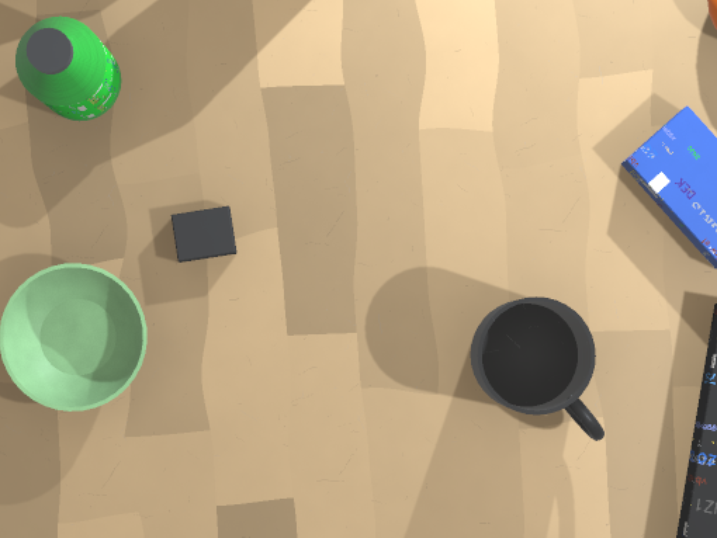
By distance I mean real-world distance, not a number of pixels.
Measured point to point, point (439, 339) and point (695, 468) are 21 centimeters apart.
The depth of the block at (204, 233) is 166 centimeters.
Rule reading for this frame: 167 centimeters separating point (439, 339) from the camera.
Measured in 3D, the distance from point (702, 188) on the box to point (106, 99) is 44 centimeters.
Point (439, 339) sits 167 centimeters from the camera.
